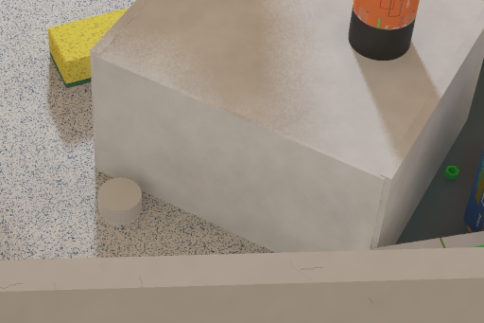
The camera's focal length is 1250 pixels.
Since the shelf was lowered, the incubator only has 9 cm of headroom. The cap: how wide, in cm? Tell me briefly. Roughly 4 cm.
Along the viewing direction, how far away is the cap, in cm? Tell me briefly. Looks like 125 cm.
